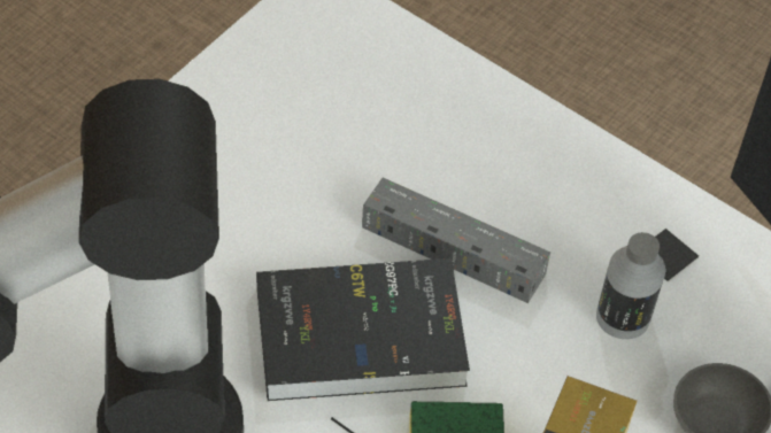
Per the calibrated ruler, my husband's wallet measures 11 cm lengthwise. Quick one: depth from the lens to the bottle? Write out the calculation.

Real size ≈ 5.3 cm
Edges: (605, 277), (658, 293)
Size in the image = √((658 − 605)² + (293 − 277)²) = 55 px
Focal length ≈ 1790 px
Distance = focal length × real size / size in the image = 1790 × 5.3 / 55 = 172.5 cm
